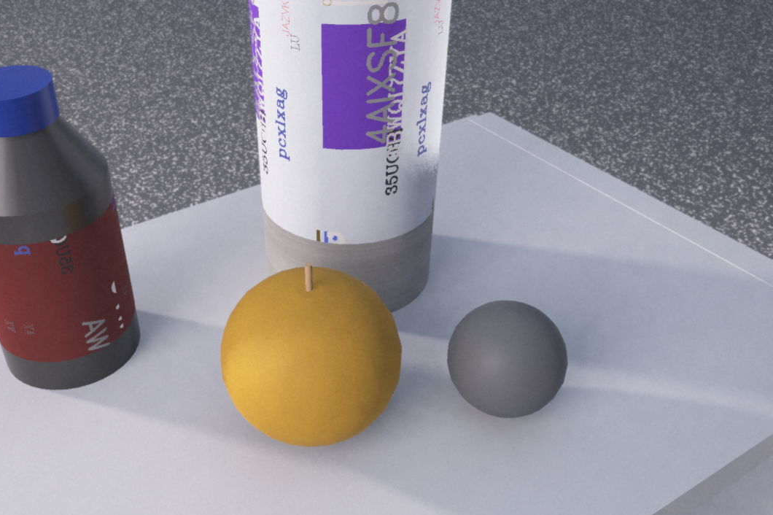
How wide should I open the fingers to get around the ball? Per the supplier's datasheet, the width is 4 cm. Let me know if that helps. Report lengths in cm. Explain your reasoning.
Actual size = 4.0 cm (given)
So the width is 4.0 cm.
